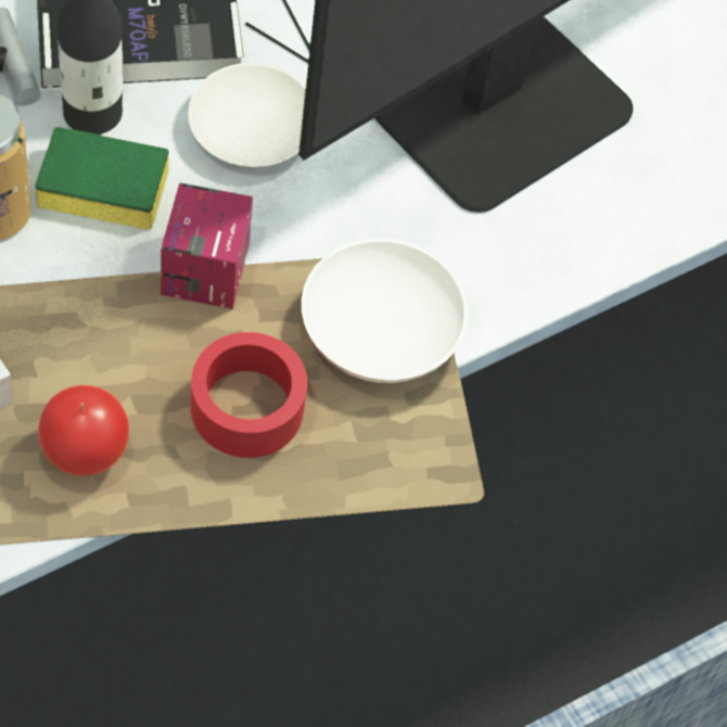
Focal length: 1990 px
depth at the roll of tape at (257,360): 1.81 m
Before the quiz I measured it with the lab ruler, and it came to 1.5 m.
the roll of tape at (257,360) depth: 1.5 m
